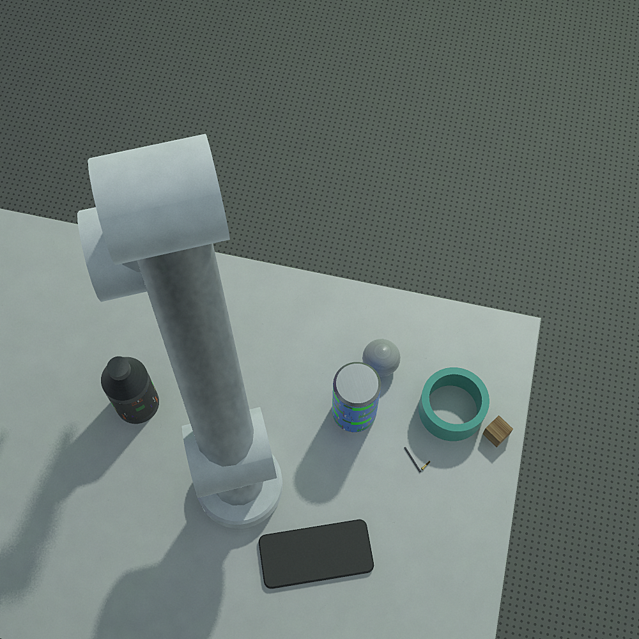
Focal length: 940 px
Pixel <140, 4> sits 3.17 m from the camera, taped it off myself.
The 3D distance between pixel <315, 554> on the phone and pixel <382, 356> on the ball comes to 0.33 m.
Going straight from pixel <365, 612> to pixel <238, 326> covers 0.52 m.
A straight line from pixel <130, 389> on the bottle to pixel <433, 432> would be 0.5 m long.
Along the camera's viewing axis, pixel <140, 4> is 3.17 m out.
